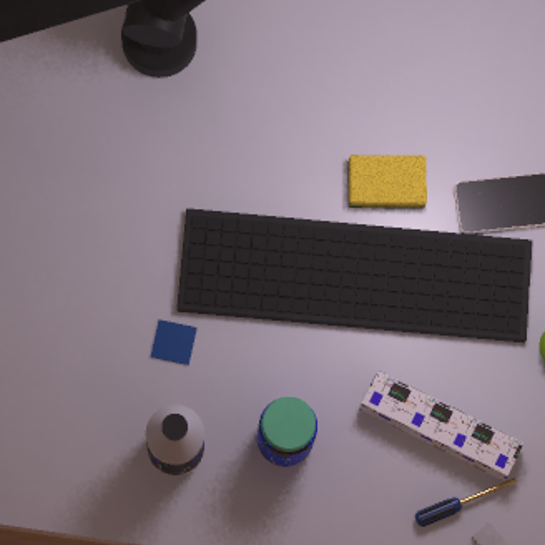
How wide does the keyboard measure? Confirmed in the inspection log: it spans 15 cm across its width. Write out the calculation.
Real size ≈ 15.0 cm (your figure)
Answer: 15.0 cm
